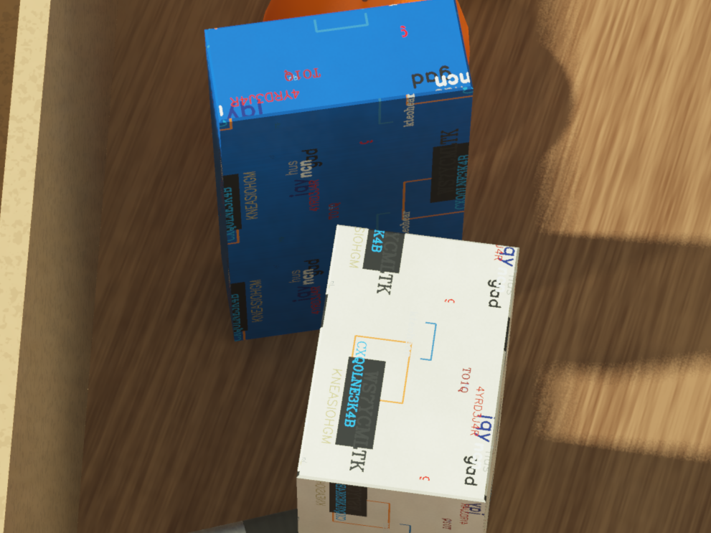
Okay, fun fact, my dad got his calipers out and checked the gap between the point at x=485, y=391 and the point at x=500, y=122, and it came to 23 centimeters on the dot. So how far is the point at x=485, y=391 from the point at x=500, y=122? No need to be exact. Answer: 23 centimeters
